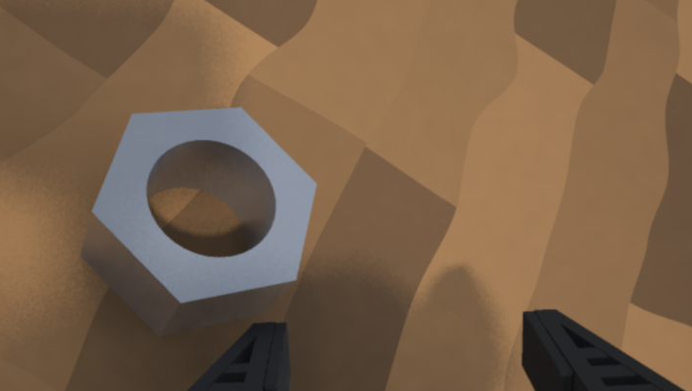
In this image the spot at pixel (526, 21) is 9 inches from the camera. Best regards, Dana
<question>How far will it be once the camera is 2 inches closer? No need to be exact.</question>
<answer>7 inches.</answer>
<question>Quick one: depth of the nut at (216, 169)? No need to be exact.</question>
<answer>6 inches.</answer>
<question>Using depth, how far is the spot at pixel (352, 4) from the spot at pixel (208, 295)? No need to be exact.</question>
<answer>4 inches.</answer>
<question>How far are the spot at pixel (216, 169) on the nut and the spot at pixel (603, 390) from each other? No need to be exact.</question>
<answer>3 inches.</answer>
